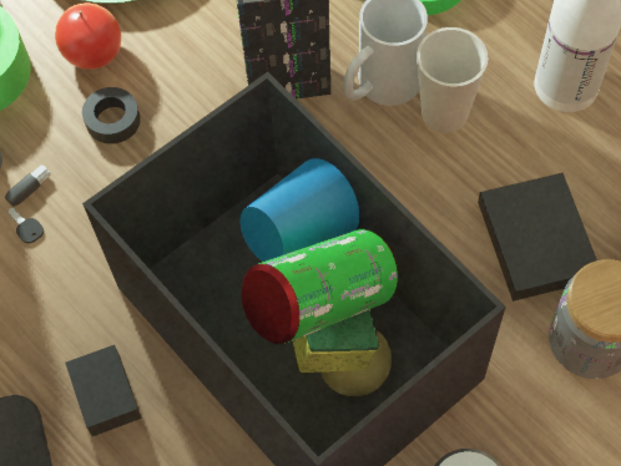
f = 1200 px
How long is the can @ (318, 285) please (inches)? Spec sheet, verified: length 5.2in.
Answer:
5.2in
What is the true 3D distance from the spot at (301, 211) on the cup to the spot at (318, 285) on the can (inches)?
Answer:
4.1in
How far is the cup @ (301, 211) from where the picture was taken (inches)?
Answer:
40.1in
